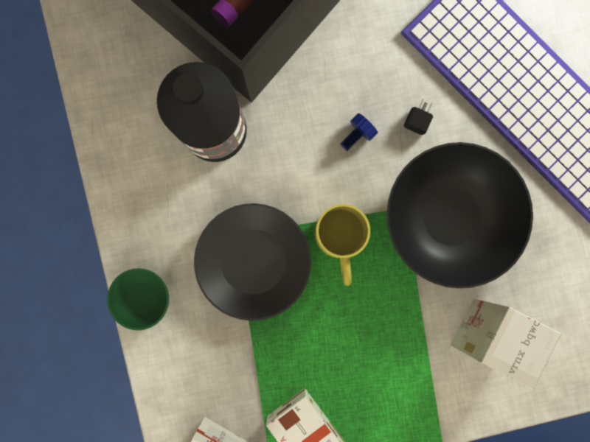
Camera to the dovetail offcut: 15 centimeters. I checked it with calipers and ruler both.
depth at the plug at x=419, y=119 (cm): 120.2
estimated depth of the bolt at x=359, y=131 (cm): 120.7
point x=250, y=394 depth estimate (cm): 121.7
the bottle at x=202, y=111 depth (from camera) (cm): 95.7
